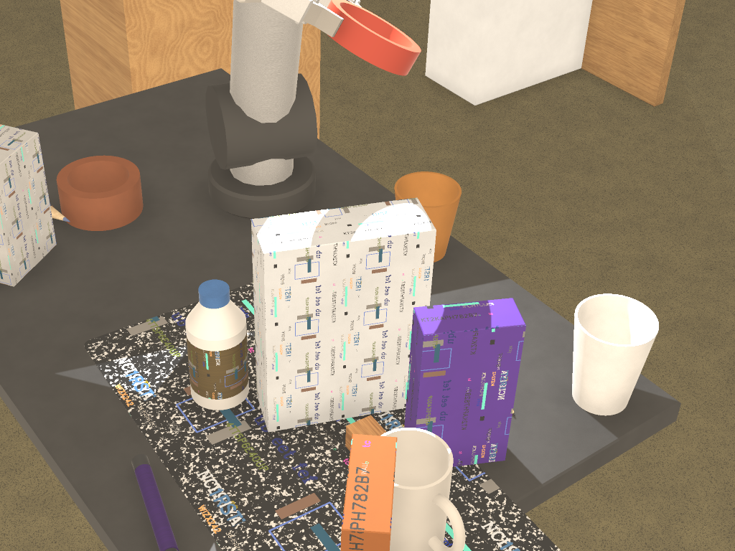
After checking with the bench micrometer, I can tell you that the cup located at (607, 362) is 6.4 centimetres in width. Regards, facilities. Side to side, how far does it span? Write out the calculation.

Physical span = 6.4 cm (given)
There's nothing to calculate: the width is 6.4 cm.
